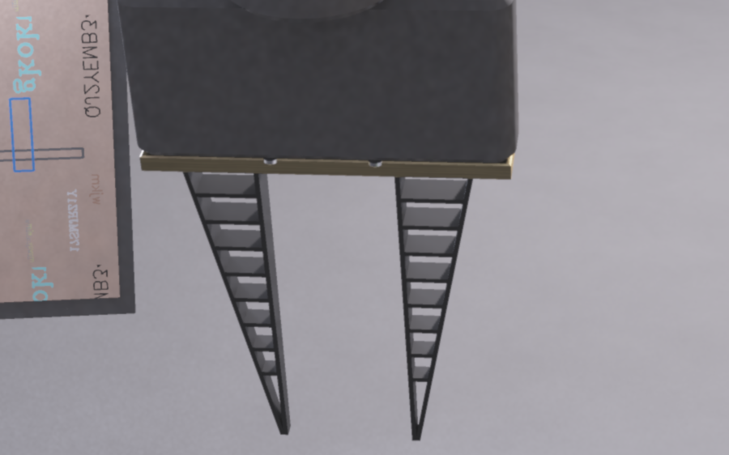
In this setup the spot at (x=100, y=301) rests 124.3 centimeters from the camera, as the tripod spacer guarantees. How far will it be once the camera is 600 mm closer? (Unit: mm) It works out to 643 mm.
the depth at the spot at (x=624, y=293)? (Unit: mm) 1572 mm from the camera.
